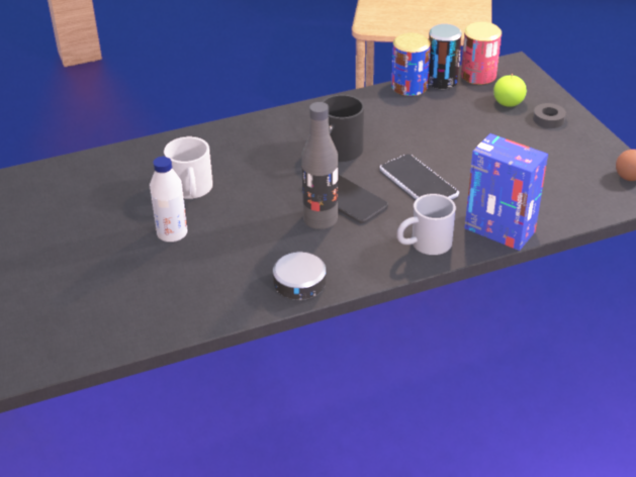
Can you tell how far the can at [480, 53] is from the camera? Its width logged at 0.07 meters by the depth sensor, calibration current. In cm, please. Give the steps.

Real size = 7.0 cm (from the question)
Edge pixels: (463, 52), (497, 55)
Size in the image = √((497 - 463)² + (55 - 52)²) = 34 px
Focal length ≈ 1010 px
Depth = focal length × real size / size in the image = 1010 × 7.0 / 34 = 207.9 cm
